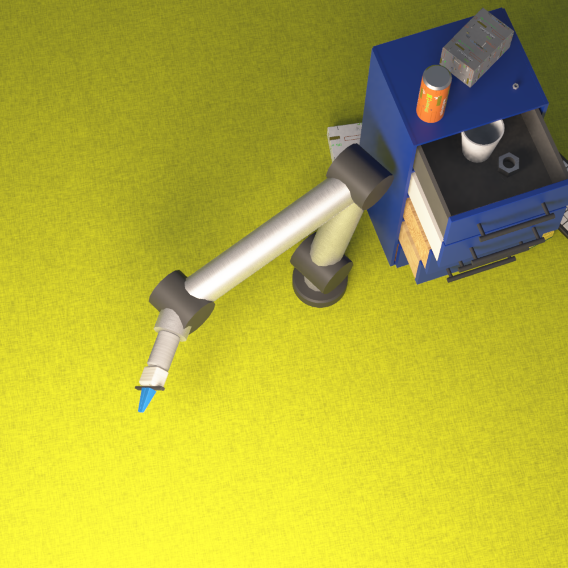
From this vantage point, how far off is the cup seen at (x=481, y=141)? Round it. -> 333 cm
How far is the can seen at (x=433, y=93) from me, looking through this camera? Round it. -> 312 cm
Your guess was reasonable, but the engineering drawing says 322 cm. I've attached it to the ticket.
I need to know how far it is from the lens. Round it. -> 322 cm
